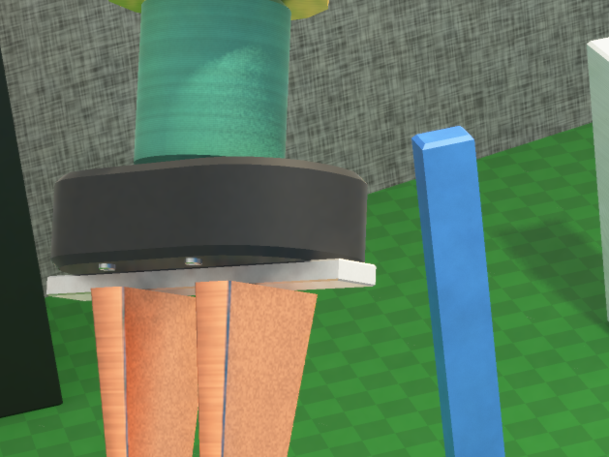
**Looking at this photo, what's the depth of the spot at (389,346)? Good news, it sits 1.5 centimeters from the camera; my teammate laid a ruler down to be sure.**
About 313 centimeters, going by the photo. Is 1.5 centimeters a typo?

